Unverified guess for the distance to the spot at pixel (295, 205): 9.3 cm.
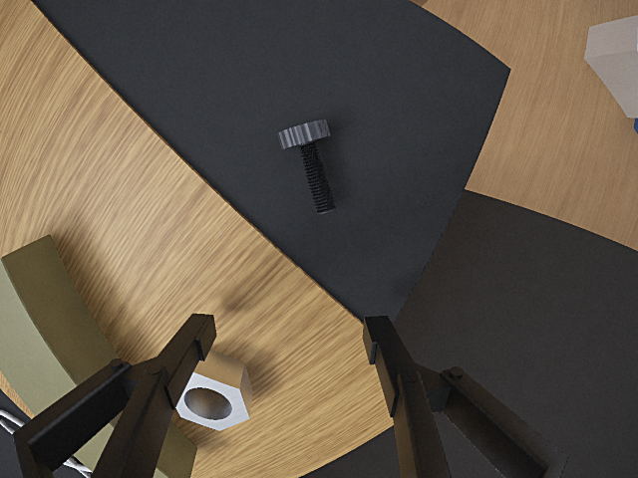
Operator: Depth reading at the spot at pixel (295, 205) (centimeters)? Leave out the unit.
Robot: 12.5
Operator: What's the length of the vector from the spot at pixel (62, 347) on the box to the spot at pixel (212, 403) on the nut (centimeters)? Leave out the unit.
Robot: 8.5
